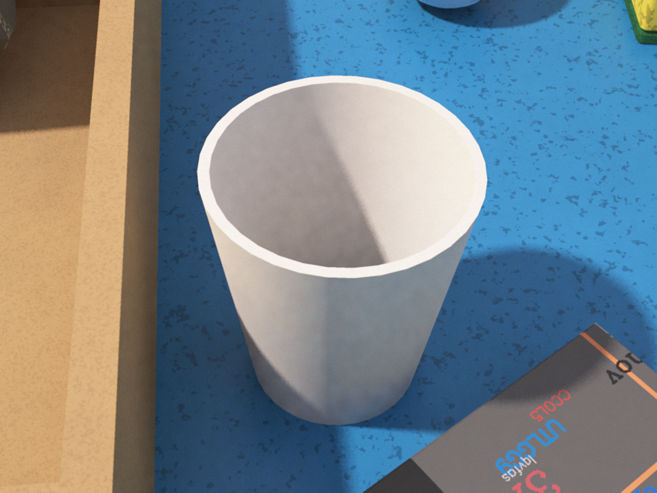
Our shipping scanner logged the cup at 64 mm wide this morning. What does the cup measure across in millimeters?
That's given as 64 mm.

